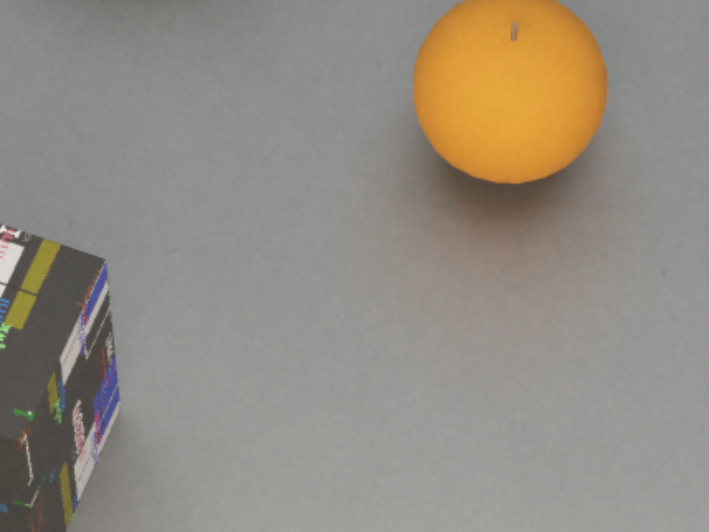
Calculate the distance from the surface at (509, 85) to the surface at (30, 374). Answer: 0.23 m
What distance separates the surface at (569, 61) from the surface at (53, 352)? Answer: 0.25 m
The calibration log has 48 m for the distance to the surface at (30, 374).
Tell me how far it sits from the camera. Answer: Roughly 1.35 m. The 48 m figure must have the wrong number or unit.
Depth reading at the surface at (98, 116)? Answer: 1.54 m
